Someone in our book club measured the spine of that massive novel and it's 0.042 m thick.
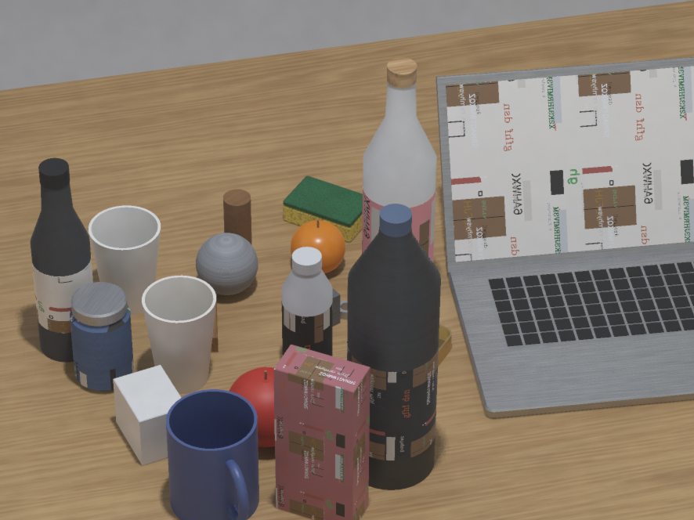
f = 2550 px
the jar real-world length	0.11 m
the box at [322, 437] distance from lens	2.4 m
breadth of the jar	0.06 m
